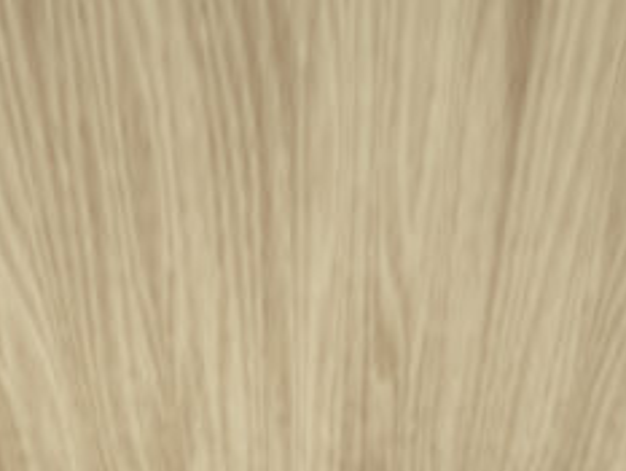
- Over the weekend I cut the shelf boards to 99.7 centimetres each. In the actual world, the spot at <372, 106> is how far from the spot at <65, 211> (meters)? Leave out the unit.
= 0.09
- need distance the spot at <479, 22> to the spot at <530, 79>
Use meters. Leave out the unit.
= 0.023
